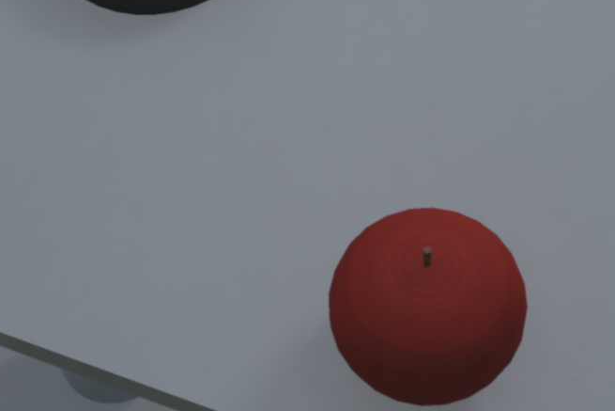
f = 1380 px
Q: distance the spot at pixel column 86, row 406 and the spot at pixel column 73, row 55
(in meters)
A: 0.293 m.
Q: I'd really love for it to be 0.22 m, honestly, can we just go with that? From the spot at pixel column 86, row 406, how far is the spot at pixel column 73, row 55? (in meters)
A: 0.293 m.
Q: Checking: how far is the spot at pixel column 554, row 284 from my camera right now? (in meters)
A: 0.534 m.
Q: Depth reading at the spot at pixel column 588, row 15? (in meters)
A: 0.596 m.
